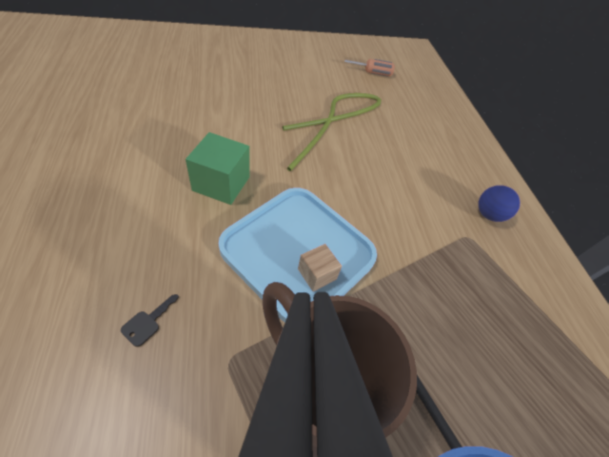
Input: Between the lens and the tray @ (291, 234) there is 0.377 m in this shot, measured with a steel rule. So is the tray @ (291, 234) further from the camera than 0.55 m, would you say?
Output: no
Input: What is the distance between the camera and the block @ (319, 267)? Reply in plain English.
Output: The depth at the block @ (319, 267) is 0.323 m.
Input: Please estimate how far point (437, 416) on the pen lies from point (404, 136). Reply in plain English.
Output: The 3D distance between point (437, 416) on the pen and point (404, 136) comes to 0.372 m.
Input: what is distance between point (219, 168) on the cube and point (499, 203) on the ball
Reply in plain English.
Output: Straight-line distance, point (219, 168) on the cube to point (499, 203) on the ball: 0.318 m.
